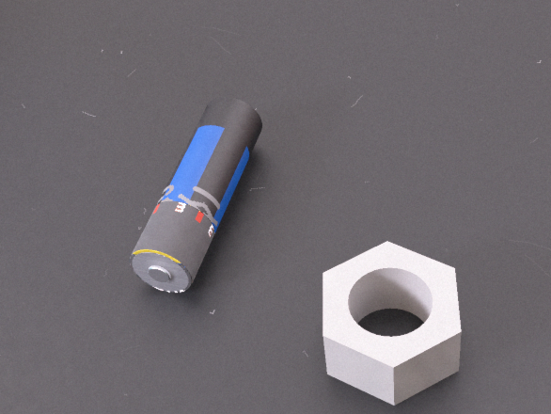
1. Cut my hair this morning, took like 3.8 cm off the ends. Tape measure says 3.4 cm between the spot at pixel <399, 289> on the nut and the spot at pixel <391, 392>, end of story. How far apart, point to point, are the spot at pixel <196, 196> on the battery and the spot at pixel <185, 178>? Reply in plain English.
A straight line from the spot at pixel <196, 196> on the battery to the spot at pixel <185, 178> would be 0.8 cm long.
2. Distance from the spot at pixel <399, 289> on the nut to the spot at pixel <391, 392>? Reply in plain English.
Measured point to point, the spot at pixel <399, 289> on the nut and the spot at pixel <391, 392> are 3.4 cm apart.
